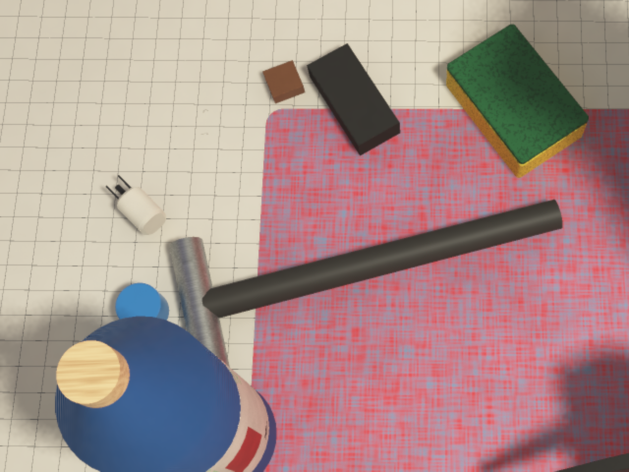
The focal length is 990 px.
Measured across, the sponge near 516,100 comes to 7.4 centimetres.
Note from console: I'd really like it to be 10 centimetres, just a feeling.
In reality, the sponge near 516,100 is 7.4 centimetres wide.
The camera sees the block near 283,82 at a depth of 83.6 centimetres.
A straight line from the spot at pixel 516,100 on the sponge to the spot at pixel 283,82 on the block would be 19.8 centimetres long.
